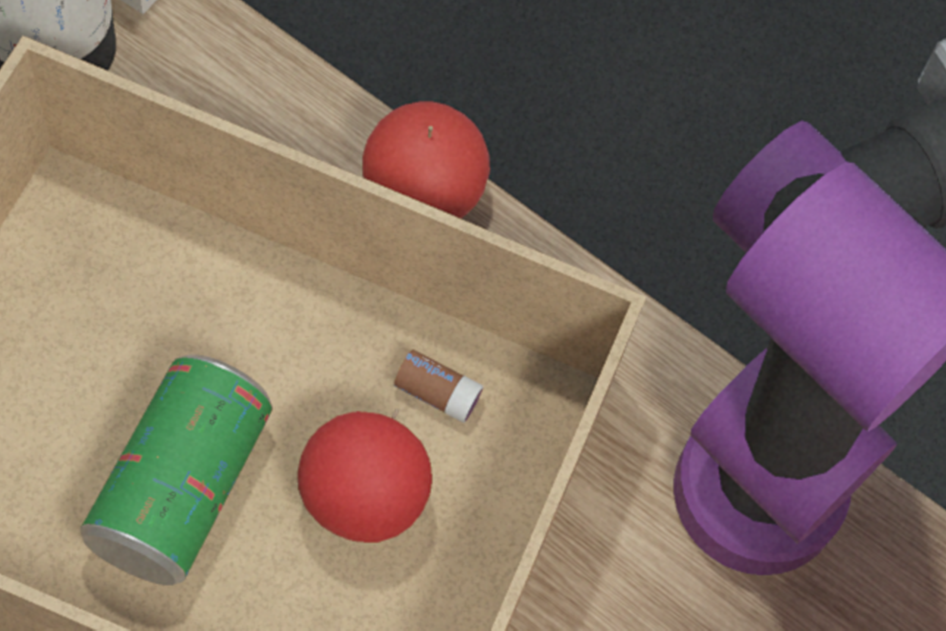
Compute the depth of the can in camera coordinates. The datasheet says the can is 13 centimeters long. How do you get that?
True span = 13.0 cm, as given
Endpoints: (123, 569), (235, 368)
Apparent span = √((235 - 123)² + (569 - 368)²) = 230 px
Focal length ≈ 1850 px
Distance = focal length × true span / apparent span = 1850 × 13.0 / 230 = 104.6 cm
